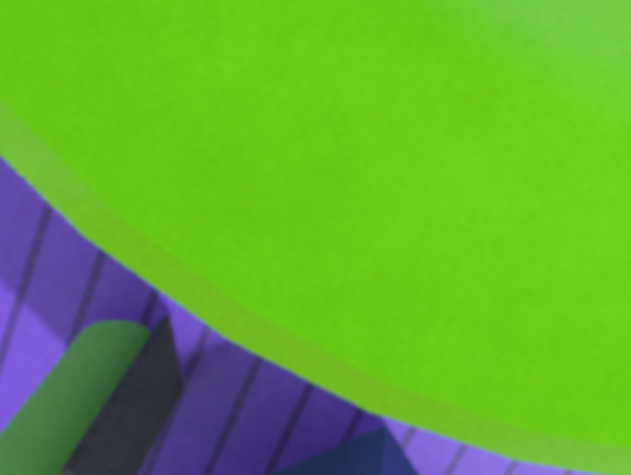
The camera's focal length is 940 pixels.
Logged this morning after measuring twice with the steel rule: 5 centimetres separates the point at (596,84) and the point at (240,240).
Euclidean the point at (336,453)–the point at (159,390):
3 centimetres
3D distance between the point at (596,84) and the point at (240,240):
5 centimetres
